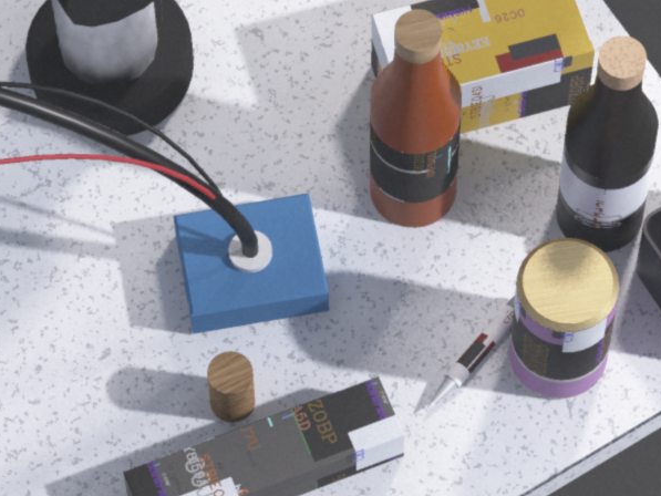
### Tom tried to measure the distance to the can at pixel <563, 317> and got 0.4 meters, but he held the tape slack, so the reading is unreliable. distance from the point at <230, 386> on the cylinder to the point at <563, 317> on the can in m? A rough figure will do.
0.2 meters

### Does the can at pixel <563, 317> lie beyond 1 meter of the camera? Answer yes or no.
yes

